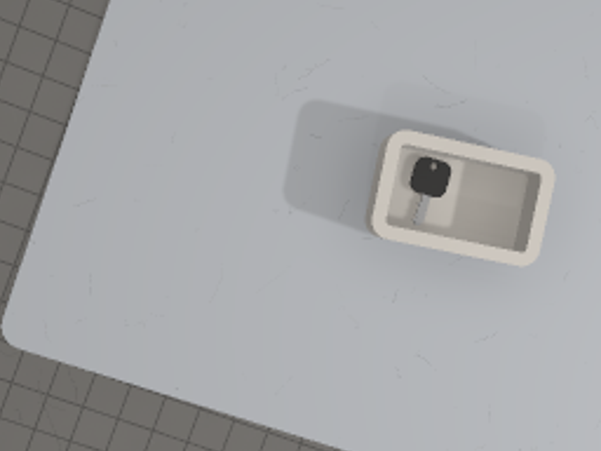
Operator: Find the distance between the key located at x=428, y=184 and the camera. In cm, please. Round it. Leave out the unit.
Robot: 44
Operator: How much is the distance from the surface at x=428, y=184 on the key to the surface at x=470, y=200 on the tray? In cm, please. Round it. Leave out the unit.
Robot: 3
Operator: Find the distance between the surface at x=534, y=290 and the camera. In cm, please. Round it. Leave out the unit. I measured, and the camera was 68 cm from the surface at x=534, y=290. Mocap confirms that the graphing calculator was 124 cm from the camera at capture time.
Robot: 68
